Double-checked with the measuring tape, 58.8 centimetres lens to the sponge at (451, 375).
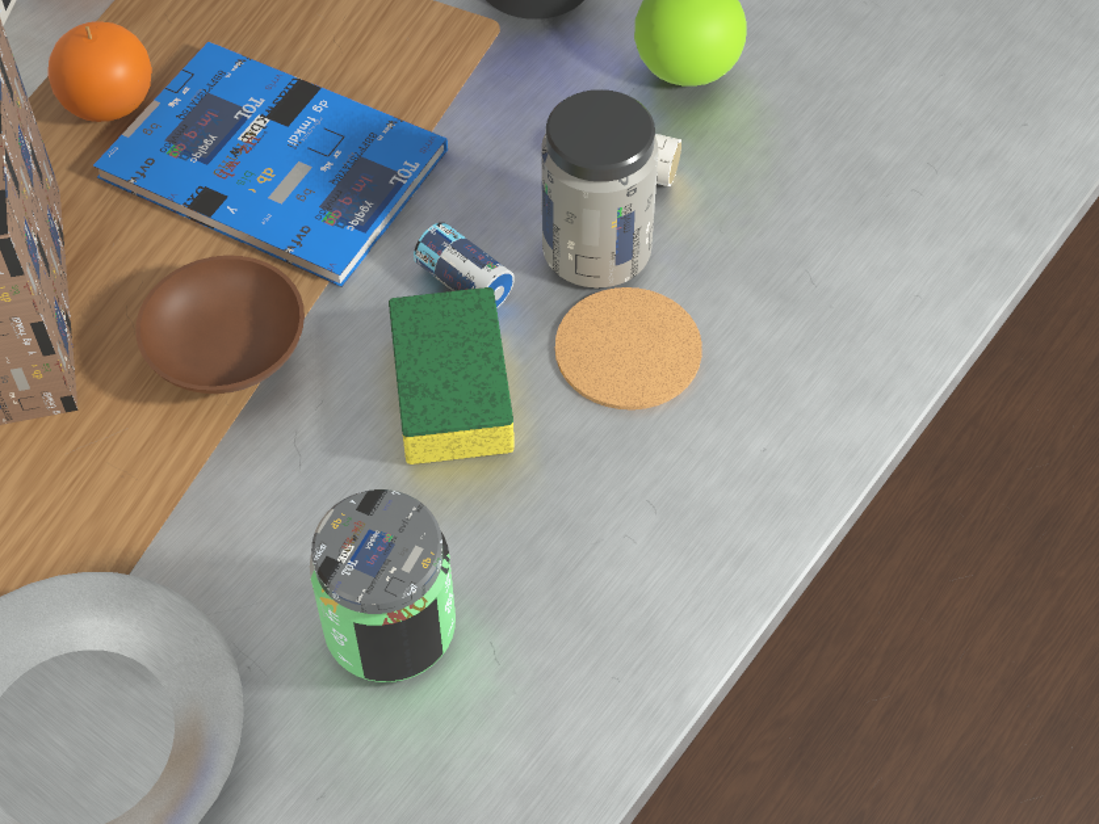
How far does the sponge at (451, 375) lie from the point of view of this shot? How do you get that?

Depth ≈ 58.8 cm (given)
No estimate is needed, so the answer is 58.8 cm.
